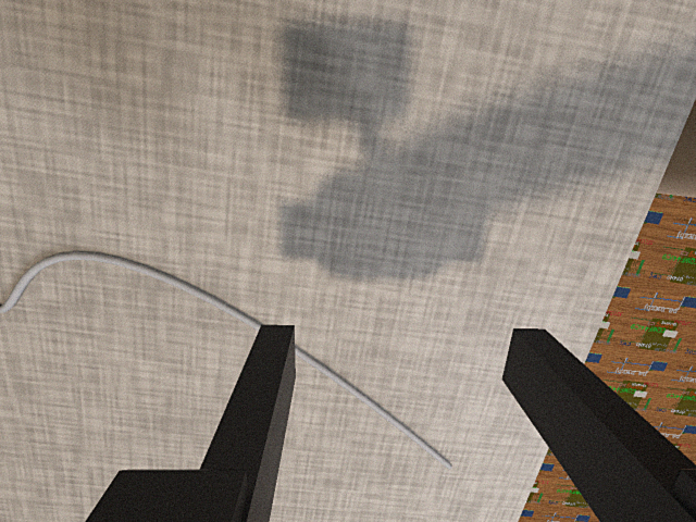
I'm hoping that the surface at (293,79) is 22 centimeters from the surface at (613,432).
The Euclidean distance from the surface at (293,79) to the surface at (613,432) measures 19 centimeters.
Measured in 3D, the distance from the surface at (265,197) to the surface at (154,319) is 11 centimeters.
